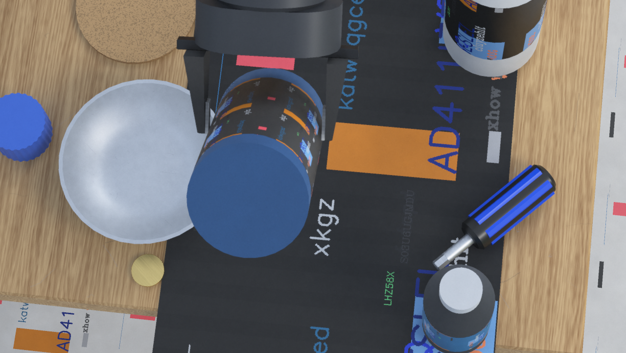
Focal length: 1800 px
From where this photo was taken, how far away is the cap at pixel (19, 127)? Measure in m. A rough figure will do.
1.39 meters.
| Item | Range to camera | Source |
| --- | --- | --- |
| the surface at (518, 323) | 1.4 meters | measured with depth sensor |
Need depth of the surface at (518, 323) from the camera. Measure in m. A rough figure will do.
1.4 meters.
